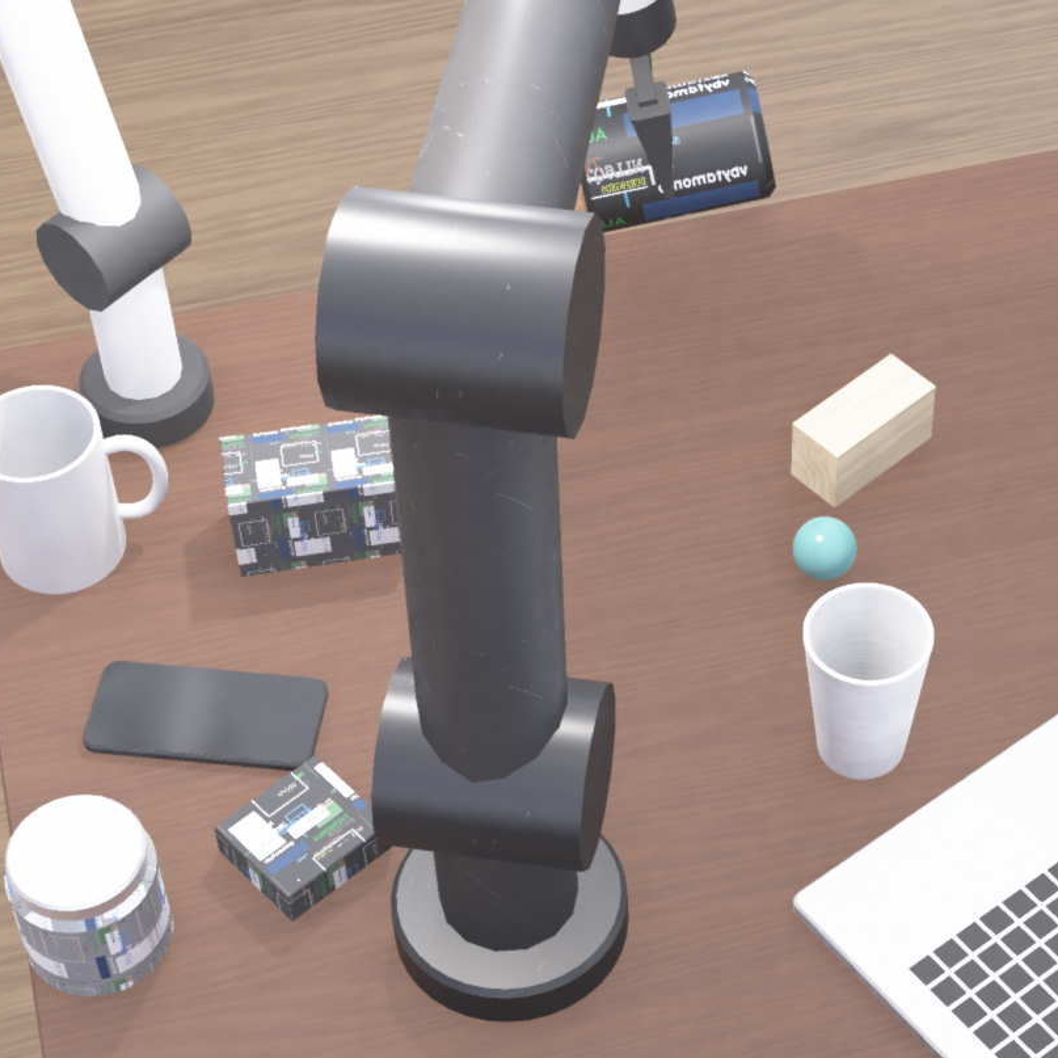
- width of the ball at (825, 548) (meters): 0.04
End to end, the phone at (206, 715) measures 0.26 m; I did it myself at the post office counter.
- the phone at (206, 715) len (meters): 0.26
